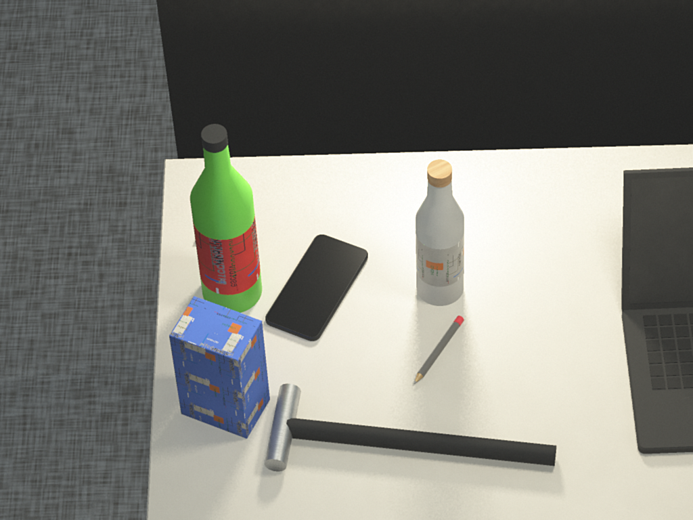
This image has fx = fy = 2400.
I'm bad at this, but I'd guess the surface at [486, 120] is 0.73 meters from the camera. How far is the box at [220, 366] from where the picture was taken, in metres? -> 2.8
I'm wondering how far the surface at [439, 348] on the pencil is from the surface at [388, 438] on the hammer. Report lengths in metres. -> 0.16
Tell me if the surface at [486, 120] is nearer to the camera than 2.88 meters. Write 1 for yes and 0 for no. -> 0
